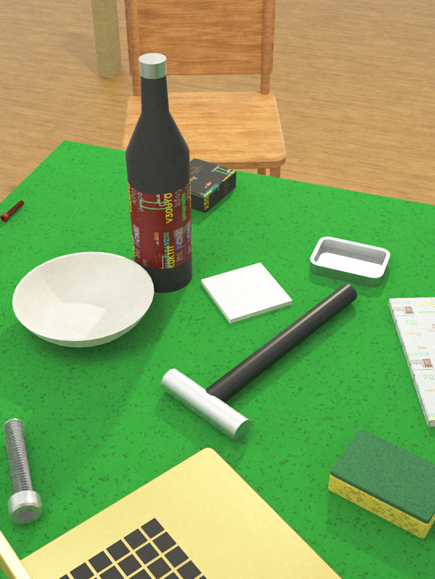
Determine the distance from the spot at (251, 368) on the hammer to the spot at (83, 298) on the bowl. approx 25 cm
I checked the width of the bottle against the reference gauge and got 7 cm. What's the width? 7 cm
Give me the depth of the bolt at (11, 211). The camera is 110 cm from the bolt at (11, 211).
